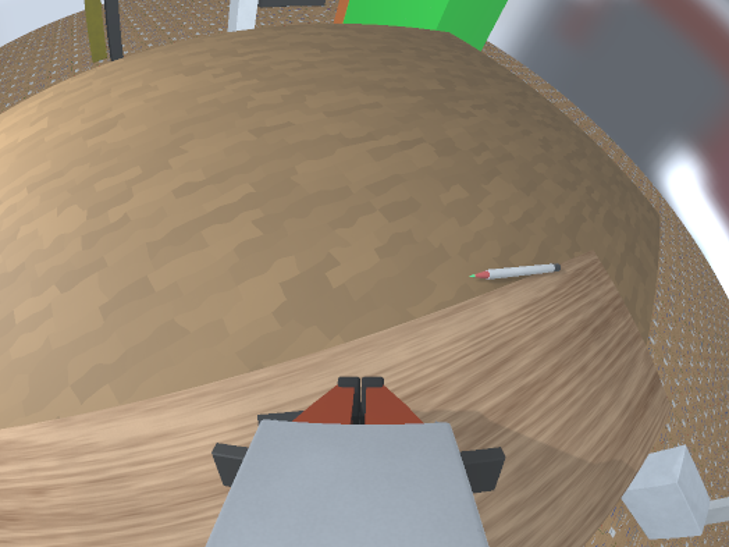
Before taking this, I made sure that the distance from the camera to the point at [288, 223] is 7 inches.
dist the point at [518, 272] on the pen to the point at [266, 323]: 6 inches.
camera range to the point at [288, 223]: 7 inches.
